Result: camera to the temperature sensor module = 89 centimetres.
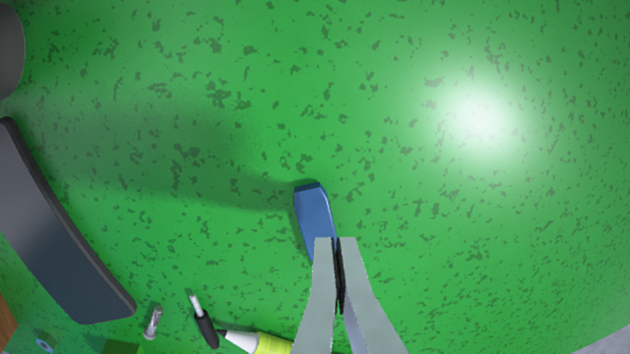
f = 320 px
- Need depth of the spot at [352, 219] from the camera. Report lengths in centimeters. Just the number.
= 15.7
